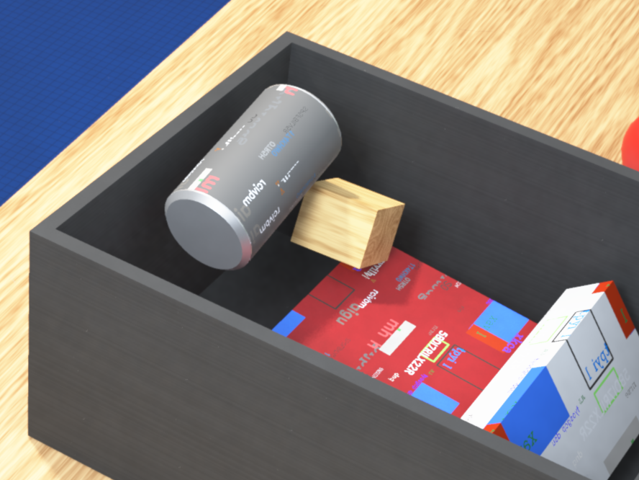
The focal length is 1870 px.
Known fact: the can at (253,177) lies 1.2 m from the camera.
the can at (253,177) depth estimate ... 1.2 m
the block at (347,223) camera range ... 1.266 m
